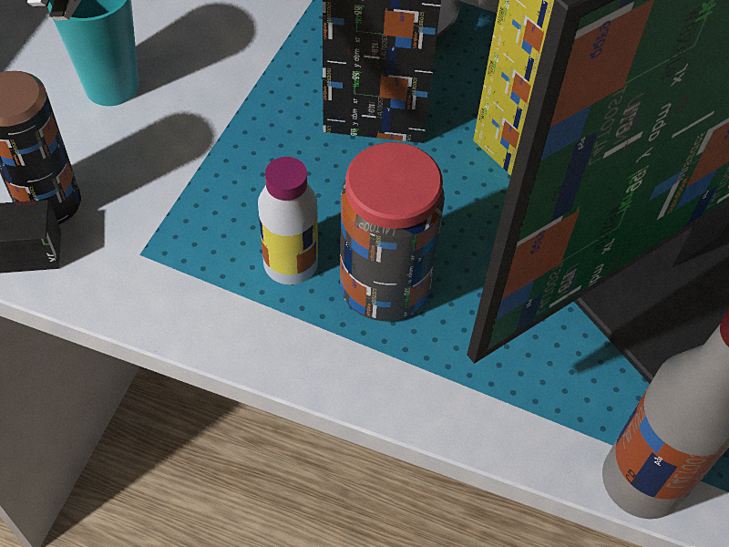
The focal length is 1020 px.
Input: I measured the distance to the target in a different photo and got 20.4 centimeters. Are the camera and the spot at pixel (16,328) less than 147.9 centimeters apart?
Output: Yes
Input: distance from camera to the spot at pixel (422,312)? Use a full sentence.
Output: In camera coordinates, the spot at pixel (422,312) has a depth of 80.2 centimeters.
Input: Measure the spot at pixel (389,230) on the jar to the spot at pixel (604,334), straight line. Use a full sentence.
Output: From the spot at pixel (389,230) on the jar to the spot at pixel (604,334) it is 21.2 centimeters.
